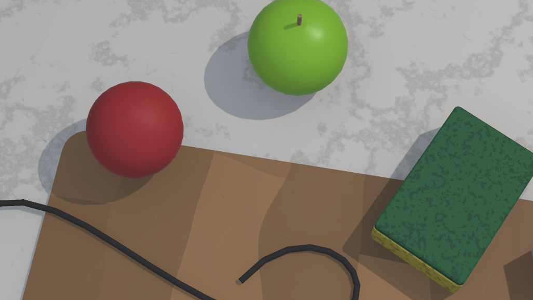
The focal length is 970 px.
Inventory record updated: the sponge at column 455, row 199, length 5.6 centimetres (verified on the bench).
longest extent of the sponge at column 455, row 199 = 5.6 centimetres
